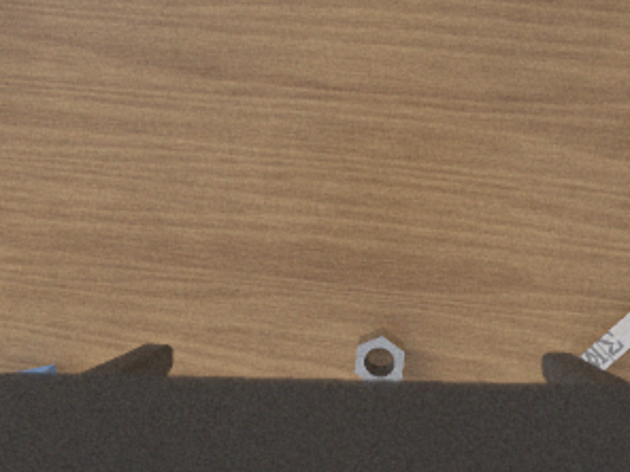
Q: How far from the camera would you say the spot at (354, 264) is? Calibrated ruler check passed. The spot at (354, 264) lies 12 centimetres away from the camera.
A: 12 centimetres
